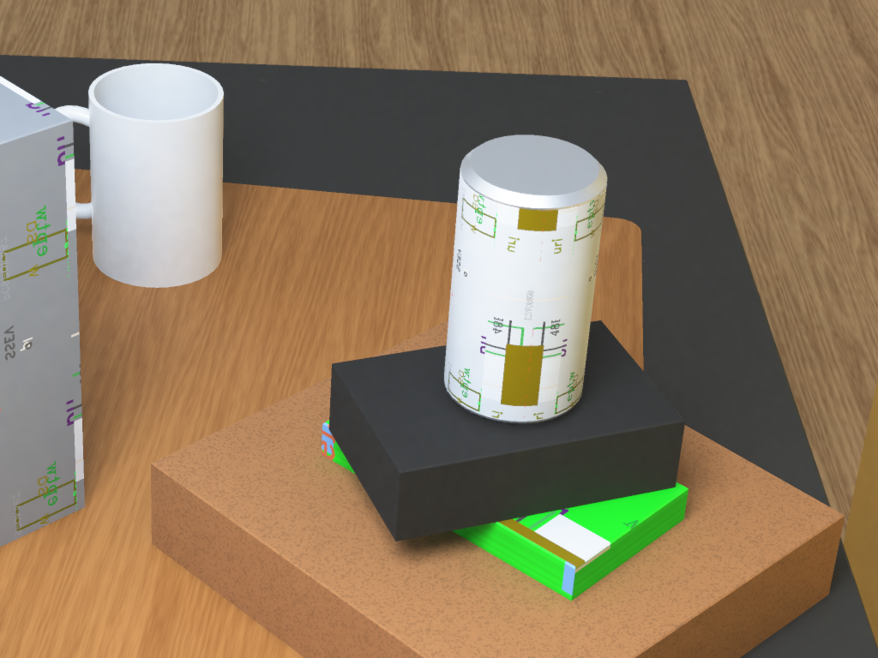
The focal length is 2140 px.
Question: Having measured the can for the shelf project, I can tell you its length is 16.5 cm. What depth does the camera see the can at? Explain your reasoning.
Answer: True size = 16.5 cm (as stated)
Opposite edges: (514, 424), (536, 135)
Size in pixels = sqrt((536 - 514)^2 + (424 - 135)^2) = 290 px
Distance = focal length * true size / size in pixels = 2140 * 16.5 / 290 = 121.8 cm
